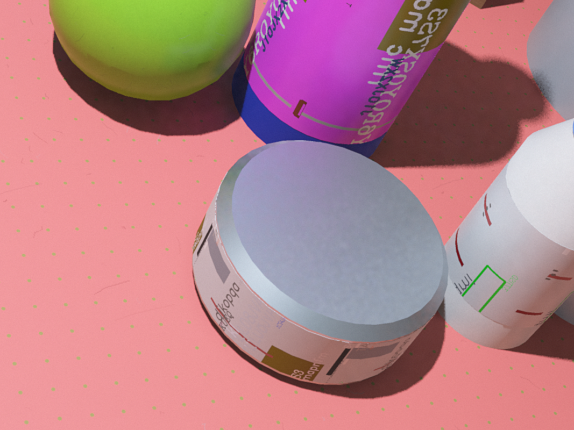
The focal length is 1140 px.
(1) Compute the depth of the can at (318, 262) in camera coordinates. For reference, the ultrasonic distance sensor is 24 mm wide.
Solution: 370 mm
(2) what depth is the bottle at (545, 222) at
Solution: 375 mm
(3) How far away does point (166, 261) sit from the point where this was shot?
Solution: 393 mm
